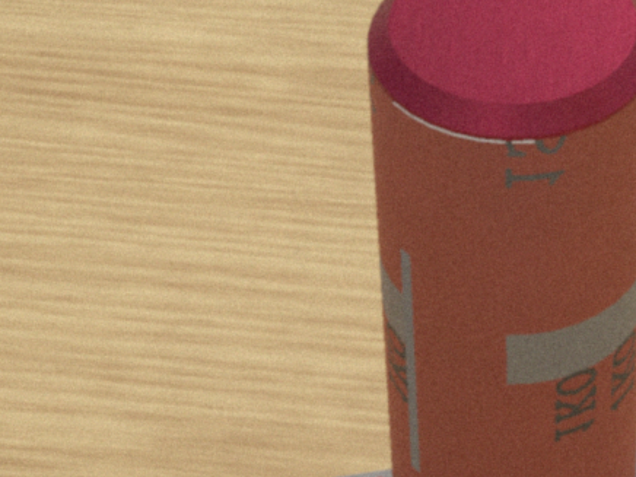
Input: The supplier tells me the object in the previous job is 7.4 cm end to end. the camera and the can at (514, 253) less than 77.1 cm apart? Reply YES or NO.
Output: YES
